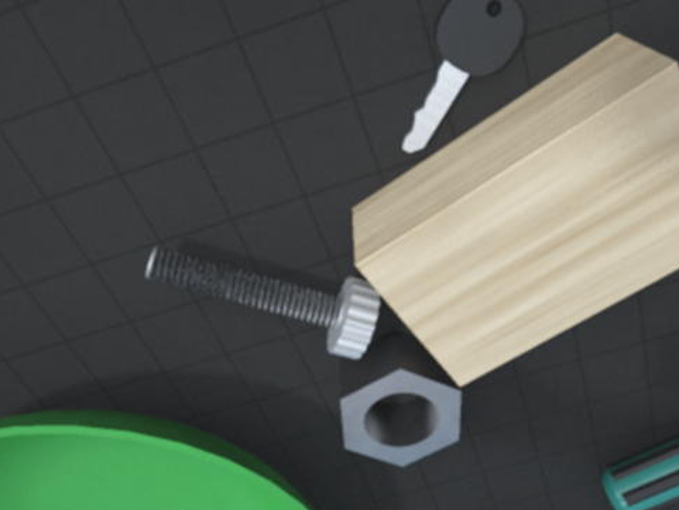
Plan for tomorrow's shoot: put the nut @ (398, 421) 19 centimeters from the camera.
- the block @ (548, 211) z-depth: 14.1 centimeters
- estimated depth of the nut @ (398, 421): 21 centimeters
